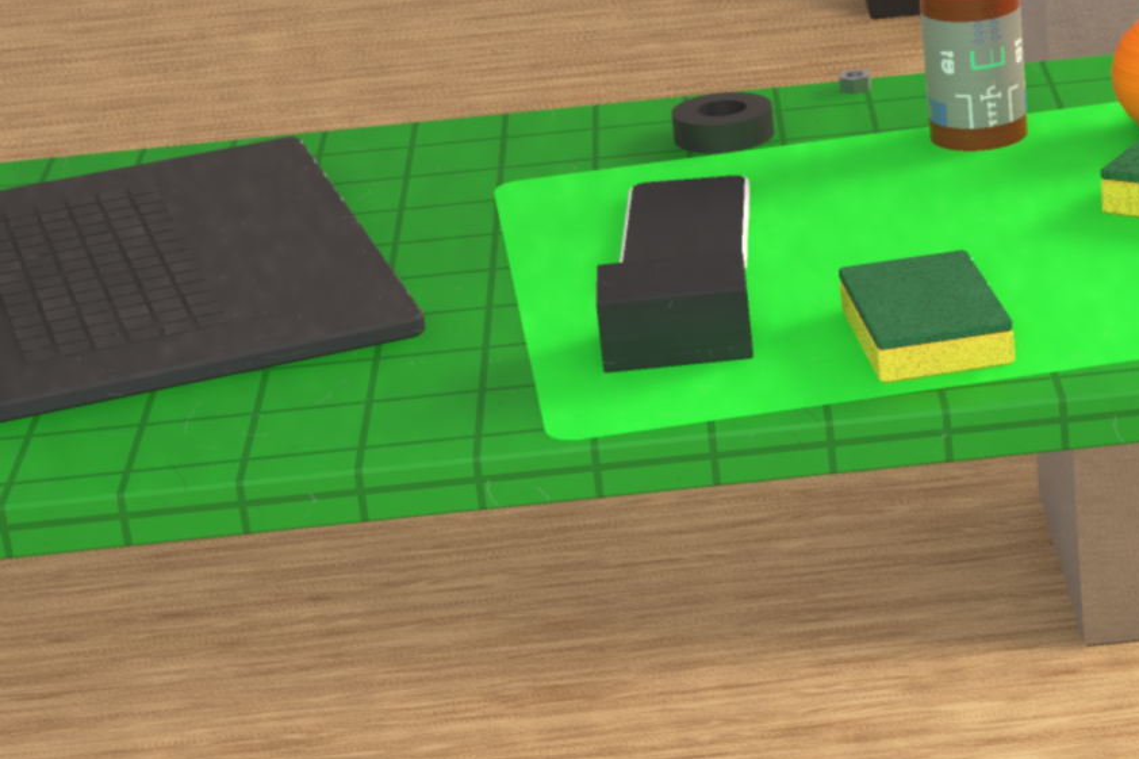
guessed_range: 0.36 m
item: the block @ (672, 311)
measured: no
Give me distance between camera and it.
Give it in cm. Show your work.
Real size ~ 7.9 cm
Endpoints: (598, 319), (748, 304)
Size in pixels = sqrt((748 - 598)**2 + (319 - 304)**2) = 151 px
Focal length ~ 3290 px
Distance from the camera = focal length * real size / size in pixels = 3290 * 7.9 / 151 = 172.1 cm
